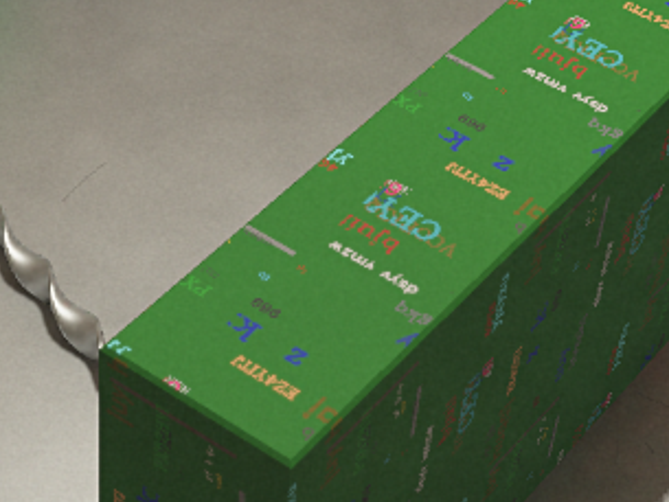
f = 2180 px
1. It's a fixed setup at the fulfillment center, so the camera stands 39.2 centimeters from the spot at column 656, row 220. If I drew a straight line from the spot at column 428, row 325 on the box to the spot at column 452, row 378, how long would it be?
2.1 centimeters
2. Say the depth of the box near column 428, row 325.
It's 32.1 centimeters away.
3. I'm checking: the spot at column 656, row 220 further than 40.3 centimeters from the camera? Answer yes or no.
no
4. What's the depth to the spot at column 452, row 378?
33.9 centimeters.
